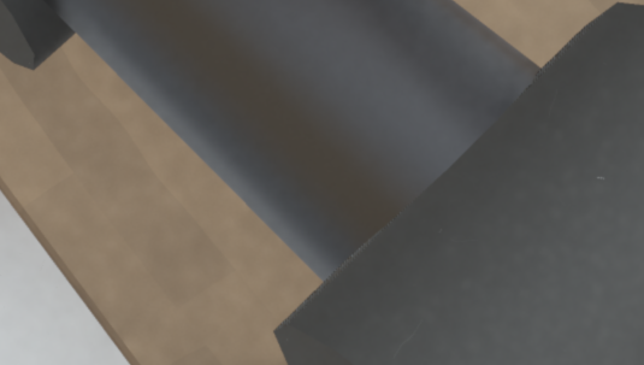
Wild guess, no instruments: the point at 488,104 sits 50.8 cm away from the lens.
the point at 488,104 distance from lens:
37 cm
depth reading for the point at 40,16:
49.1 cm
